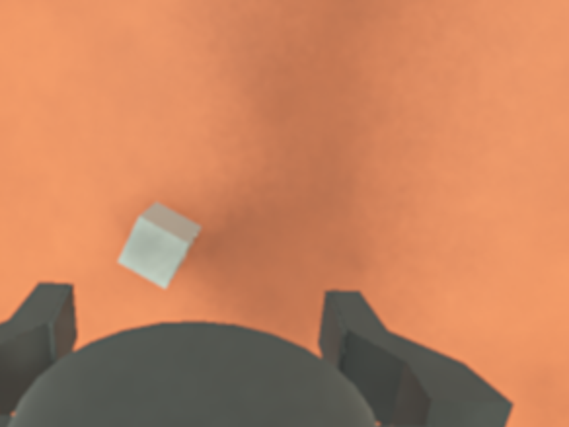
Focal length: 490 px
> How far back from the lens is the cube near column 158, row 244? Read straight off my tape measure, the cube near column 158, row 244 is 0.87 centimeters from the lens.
That 0.87 centimeters doesn't fit this picture. I'd estimate 23.5 centimeters.
